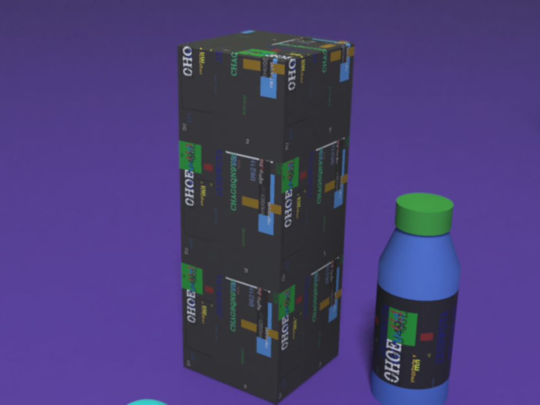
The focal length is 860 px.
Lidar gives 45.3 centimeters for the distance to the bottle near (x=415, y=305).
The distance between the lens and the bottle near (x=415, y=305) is 45.3 centimeters.
